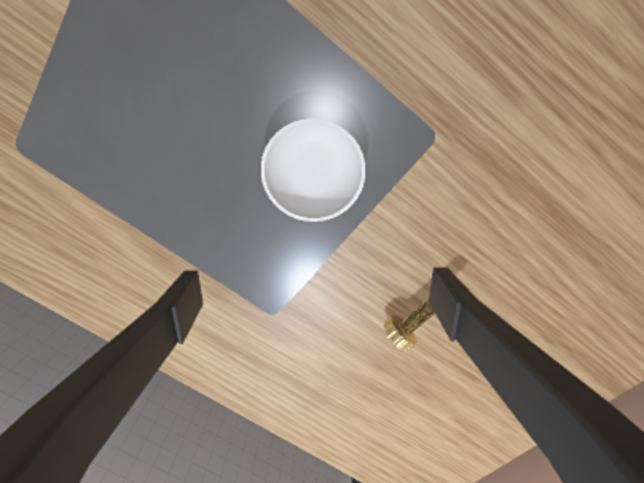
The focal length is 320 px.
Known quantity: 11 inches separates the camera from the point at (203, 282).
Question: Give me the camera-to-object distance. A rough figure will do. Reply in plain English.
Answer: 11 inches, as you mentioned.

